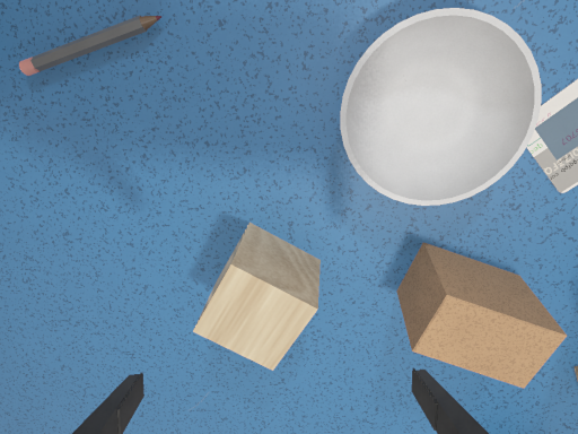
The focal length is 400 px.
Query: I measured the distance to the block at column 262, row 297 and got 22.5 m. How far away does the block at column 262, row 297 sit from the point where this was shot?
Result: About 22.5 centimeters, going by the photo. Is 22.5 m a typo?
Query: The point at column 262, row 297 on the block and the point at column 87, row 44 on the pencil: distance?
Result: ~17.2 centimeters
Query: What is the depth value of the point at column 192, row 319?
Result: ~30.6 centimeters
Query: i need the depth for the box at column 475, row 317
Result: ~21 centimeters
